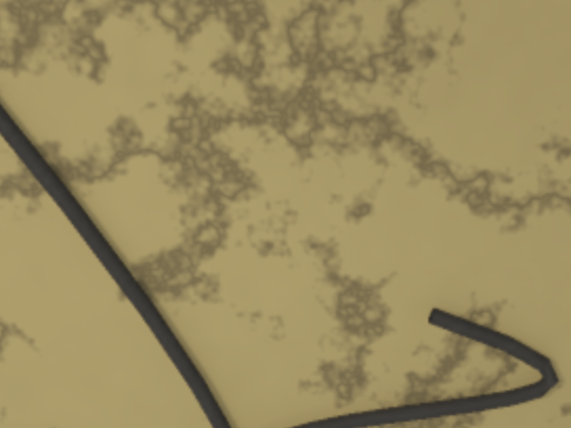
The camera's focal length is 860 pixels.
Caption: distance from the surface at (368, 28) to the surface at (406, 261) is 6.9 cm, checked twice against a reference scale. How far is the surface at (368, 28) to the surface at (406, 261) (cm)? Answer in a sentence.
It comes to 6.9 centimetres.
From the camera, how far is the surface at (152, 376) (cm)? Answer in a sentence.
The depth is 27.5 centimetres.
